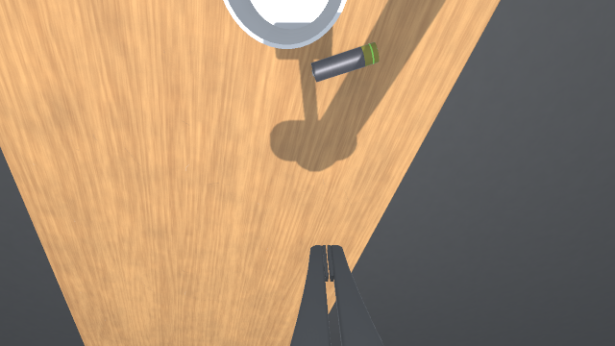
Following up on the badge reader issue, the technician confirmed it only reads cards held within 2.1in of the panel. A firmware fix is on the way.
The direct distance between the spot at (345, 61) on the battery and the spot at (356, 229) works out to 10.7in.
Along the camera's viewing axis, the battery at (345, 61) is 11.2in out.
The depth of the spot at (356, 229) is 17.8in.
